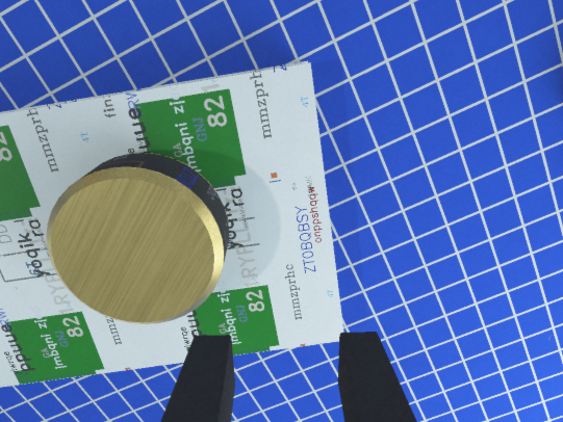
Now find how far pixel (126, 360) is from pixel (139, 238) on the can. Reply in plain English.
In the real scene, pixel (139, 238) on the can and pixel (126, 360) are separated by 11.2 cm, point to point.
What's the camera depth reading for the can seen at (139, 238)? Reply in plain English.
Measured from the camera, the can seen at (139, 238) is 20 cm away.
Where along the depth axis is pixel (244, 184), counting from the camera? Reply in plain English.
Measured from the camera, pixel (244, 184) is 22.8 cm away.
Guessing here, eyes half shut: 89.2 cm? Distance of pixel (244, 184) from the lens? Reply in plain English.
The depth of pixel (244, 184) is 22.8 cm.
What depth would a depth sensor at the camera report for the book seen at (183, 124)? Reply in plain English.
The book seen at (183, 124) sits 21.5 cm from the camera.
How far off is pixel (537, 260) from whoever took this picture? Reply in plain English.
The z-distance from the camera to pixel (537, 260) is 26.9 cm.
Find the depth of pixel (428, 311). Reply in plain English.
Measured from the camera, pixel (428, 311) is 28.2 cm away.
